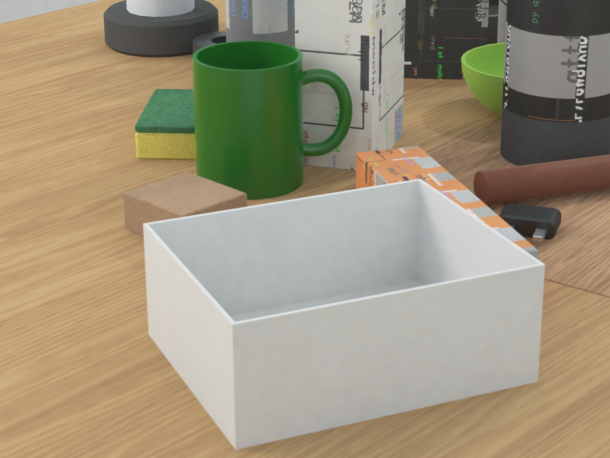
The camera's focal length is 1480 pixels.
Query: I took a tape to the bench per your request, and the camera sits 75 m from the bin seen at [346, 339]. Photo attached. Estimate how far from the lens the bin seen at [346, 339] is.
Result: I think there's been a mix-up: it looks like 75cm, not 75 m.
